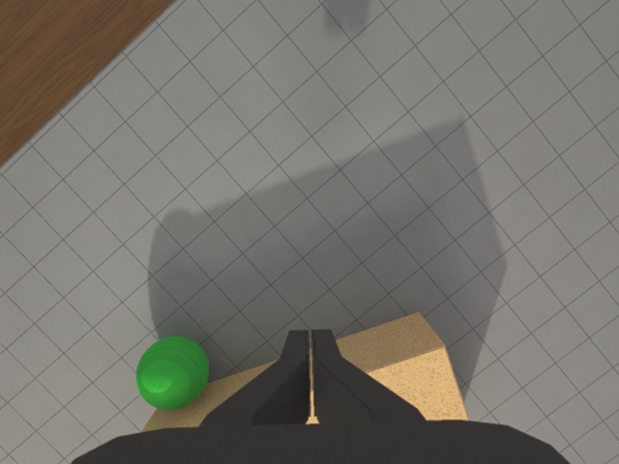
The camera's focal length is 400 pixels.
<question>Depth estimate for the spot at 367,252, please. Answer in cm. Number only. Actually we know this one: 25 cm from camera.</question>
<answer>25</answer>
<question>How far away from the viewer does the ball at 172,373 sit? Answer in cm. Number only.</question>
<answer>22</answer>
